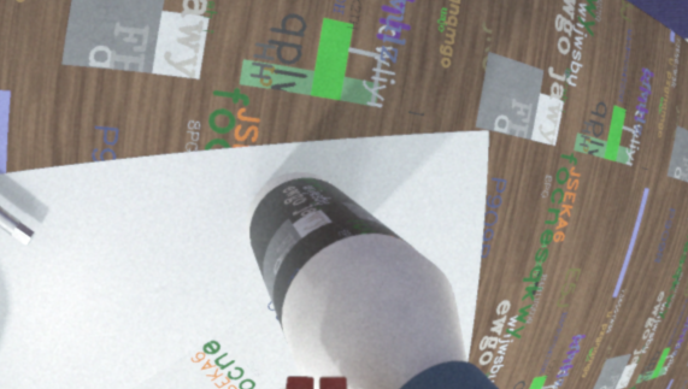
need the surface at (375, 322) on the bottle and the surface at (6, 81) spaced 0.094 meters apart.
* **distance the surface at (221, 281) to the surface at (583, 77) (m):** 0.28
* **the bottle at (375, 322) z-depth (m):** 0.118
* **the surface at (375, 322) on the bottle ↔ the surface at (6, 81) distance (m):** 0.21
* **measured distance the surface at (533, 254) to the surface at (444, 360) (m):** 0.238
